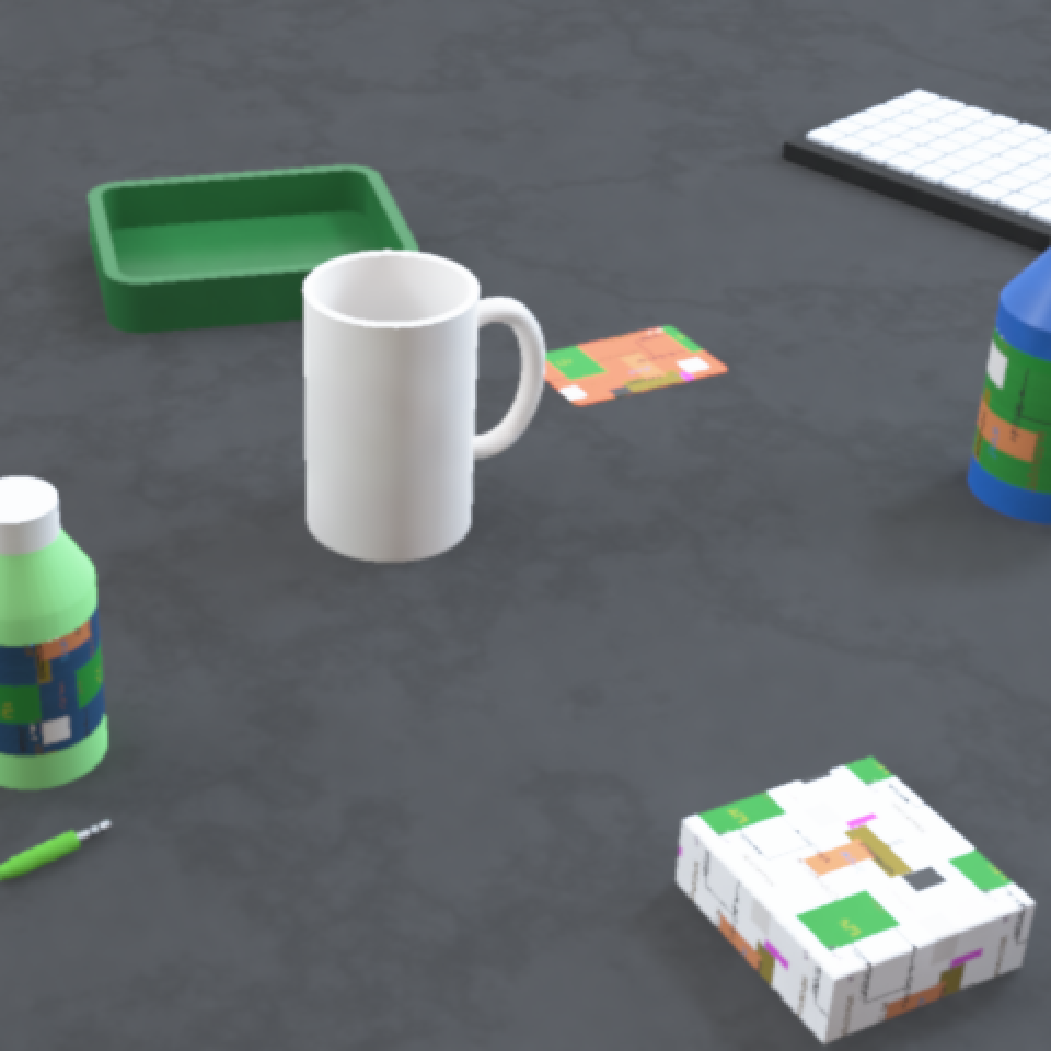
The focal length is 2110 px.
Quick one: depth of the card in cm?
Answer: 103.2 cm from the camera.
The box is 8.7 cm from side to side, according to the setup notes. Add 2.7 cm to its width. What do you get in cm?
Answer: It works out to 11.4 cm.
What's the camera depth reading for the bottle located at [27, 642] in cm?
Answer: That's 72.4 cm.
